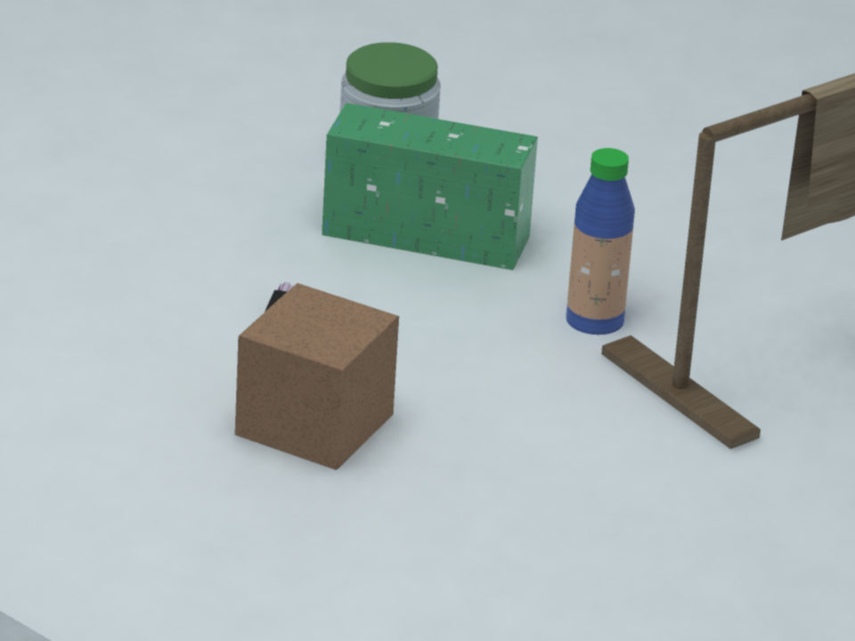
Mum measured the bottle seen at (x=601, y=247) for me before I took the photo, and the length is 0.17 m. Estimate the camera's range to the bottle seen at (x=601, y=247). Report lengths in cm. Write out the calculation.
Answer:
Real size ~ 17.0 cm, as given
Edge pixels: (593, 334), (610, 148)
Size in pixels = sqrt((610 - 593)**2 + (334 - 148)**2) = 187 px
Focal length ~ 3780 px
Depth = focal length * real size / size in pixels = 3780 * 17.0 / 187 = 343.6 cm
